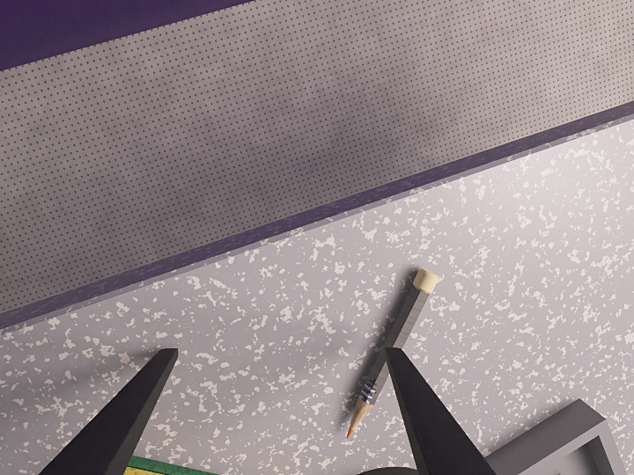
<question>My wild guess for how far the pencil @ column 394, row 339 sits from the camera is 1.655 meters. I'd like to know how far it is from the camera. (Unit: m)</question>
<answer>Looks like 0.192 meters.</answer>
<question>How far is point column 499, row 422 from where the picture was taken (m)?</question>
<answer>About 0.227 meters from the camera.</answer>
